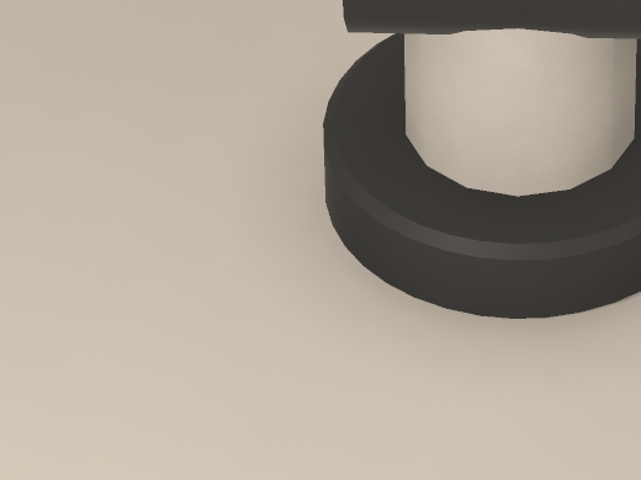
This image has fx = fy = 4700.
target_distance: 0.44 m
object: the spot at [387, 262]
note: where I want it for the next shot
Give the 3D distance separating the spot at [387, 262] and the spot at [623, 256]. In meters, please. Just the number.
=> 0.08
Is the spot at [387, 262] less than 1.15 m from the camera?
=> No.
